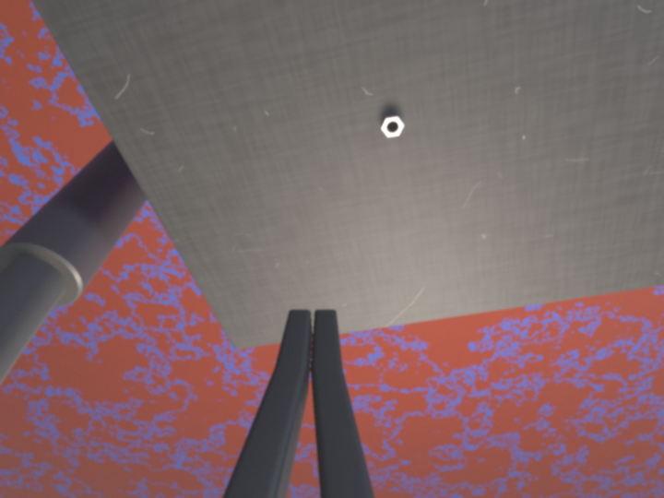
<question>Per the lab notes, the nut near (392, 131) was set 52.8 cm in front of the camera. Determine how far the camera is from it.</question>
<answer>I'll go with the given 52.8 cm.</answer>
